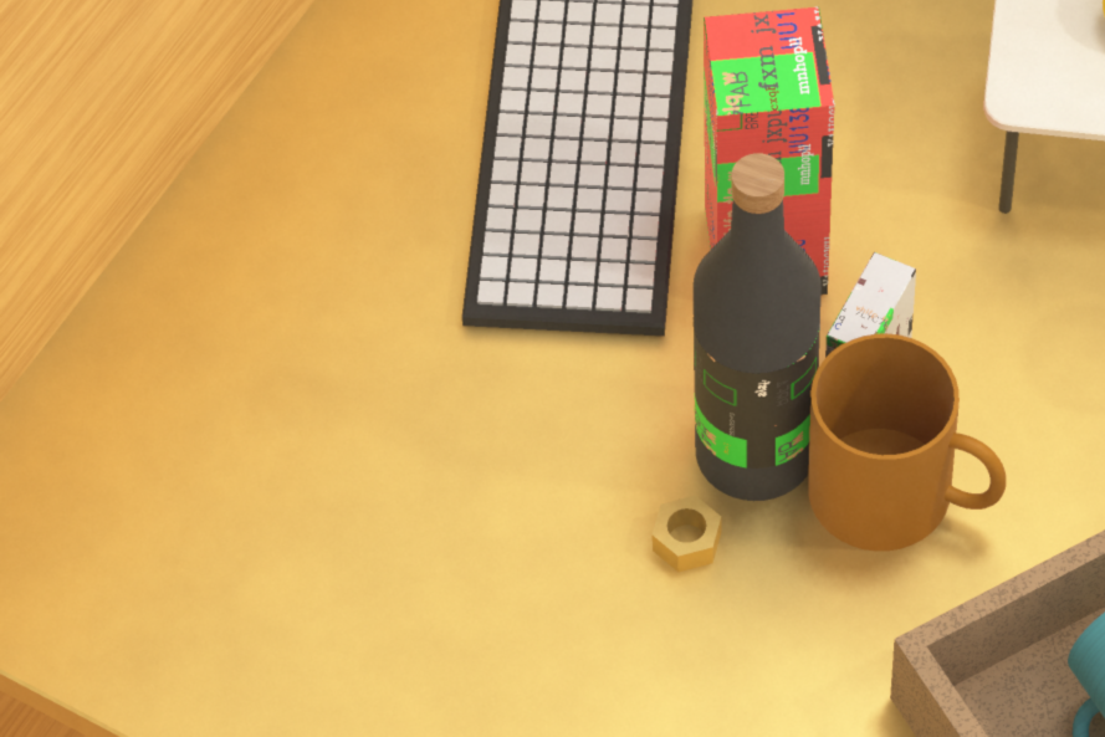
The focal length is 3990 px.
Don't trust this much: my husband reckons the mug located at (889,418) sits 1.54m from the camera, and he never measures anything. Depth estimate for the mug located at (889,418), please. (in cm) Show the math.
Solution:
Actual span ≈ 10.3 cm
Edge pixels: (808, 478), (959, 404)
Span in pixels = √((959 − 808)² + (478 − 404)²) = 168 px
Depth = focal length × actual span ÷ span in pixels = 3990 × 10.3 ÷ 168 = 244.6 cm
